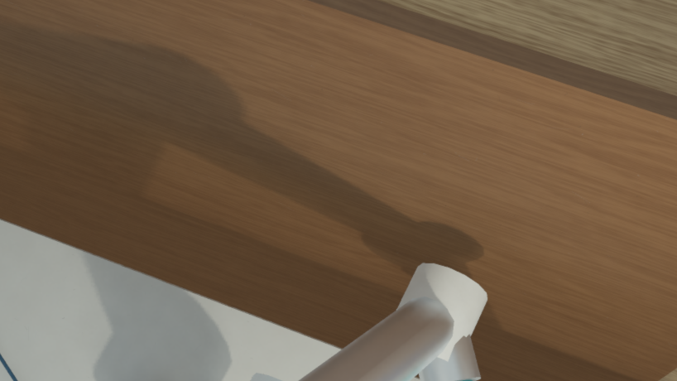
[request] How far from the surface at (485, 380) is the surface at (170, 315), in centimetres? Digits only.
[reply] 62.4
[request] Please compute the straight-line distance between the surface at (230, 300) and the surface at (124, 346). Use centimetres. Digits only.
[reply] 58.7
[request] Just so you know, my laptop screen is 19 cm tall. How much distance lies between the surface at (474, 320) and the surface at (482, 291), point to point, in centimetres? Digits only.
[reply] 3.2
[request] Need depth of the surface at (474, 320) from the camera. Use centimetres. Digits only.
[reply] 112.1
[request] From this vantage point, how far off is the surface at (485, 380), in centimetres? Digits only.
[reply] 168.3
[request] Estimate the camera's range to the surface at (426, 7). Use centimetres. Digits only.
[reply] 224
